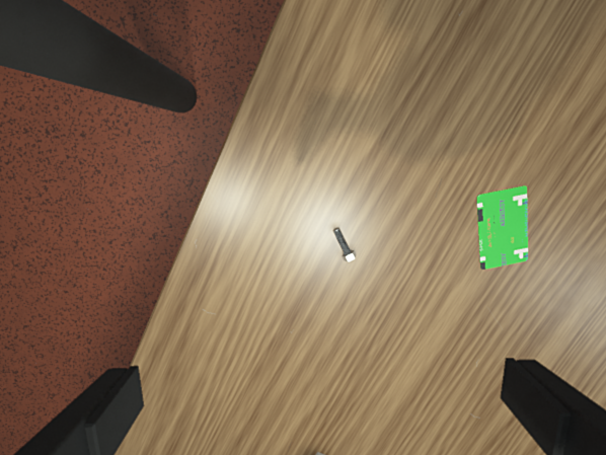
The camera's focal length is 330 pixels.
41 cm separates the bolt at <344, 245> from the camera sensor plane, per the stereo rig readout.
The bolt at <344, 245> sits 41 cm from the camera.
